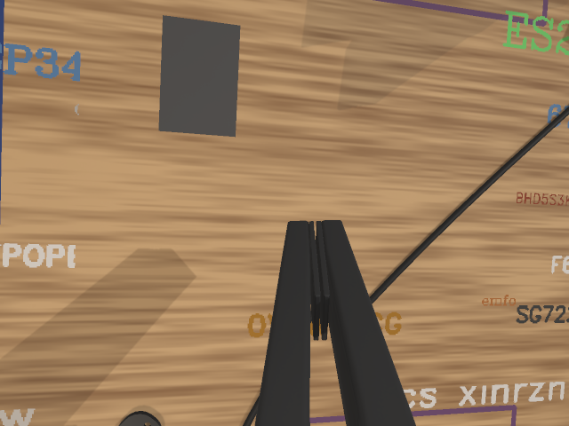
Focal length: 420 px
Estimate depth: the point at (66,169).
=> 230mm
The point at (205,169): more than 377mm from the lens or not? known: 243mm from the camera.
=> No
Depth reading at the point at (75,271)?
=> 234mm
